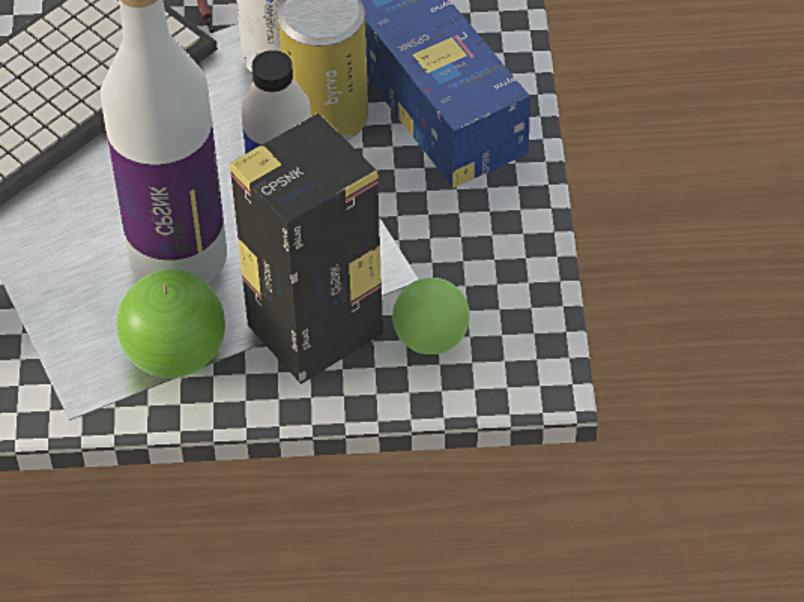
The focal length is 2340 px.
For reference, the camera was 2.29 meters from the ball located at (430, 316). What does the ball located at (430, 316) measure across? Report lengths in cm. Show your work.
Depth = 229.0 cm (from the question)
Endpoints: (392, 316), (468, 316)
Size in the image = 468 - 392 = 76 px
Actual size = depth * size in the image / focal length = 229.0 * 76 / 2340 = 7.4 cm
